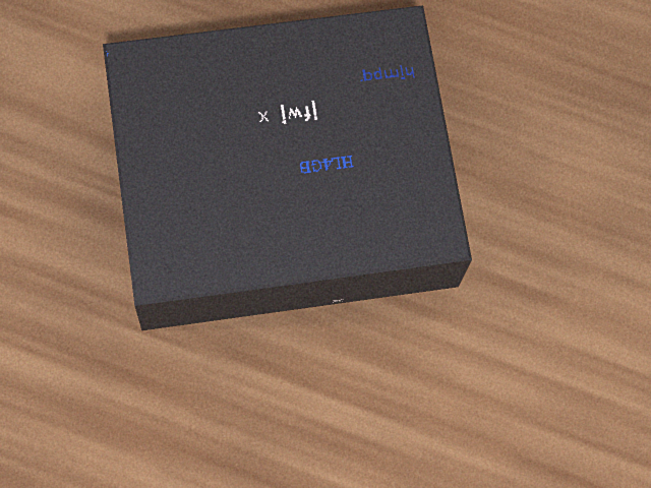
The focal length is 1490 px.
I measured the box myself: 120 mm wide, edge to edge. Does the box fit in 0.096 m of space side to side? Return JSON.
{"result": false}
